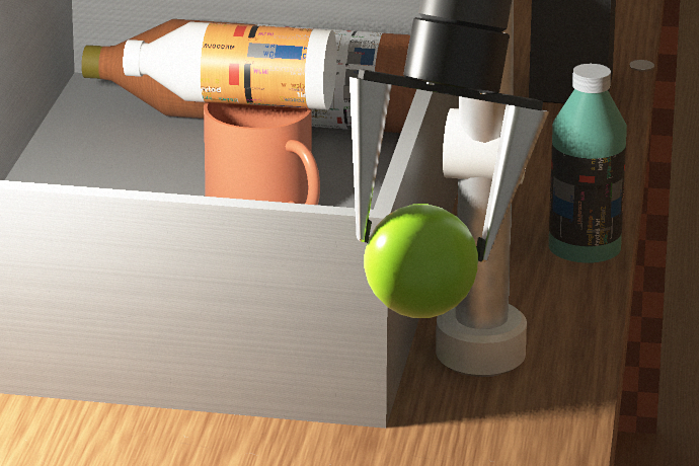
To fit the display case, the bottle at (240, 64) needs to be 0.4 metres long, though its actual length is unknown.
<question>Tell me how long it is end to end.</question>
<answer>Around 0.2 metres, longest side.</answer>
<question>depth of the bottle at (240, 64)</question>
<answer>Roughly 2.3 metres from the viewpoint.</answer>
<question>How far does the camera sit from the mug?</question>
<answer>Approximately 2.3 metres.</answer>
